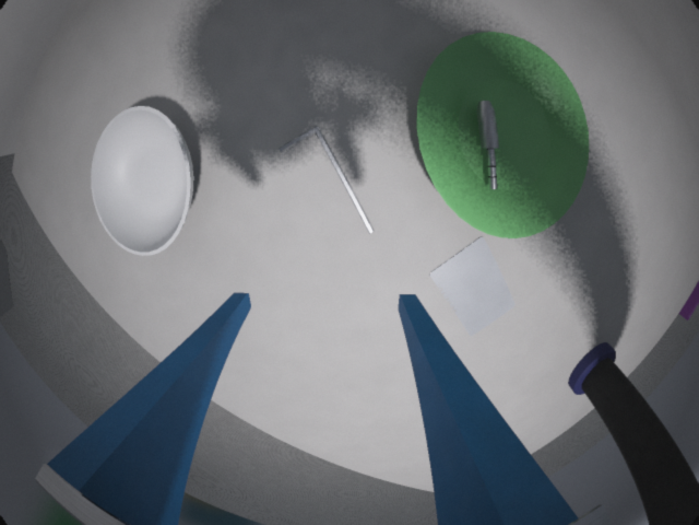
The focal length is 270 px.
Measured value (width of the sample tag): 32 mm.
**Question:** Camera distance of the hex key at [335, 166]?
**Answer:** Approximately 174 mm

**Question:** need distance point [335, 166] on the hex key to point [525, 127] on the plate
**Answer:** Approximately 150 mm

